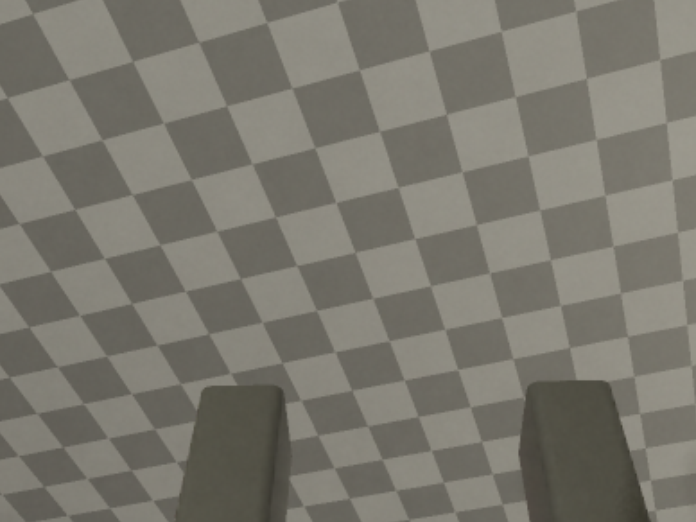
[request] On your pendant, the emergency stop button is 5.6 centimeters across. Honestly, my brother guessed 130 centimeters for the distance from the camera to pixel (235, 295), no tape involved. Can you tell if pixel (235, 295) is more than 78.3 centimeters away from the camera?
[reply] nope
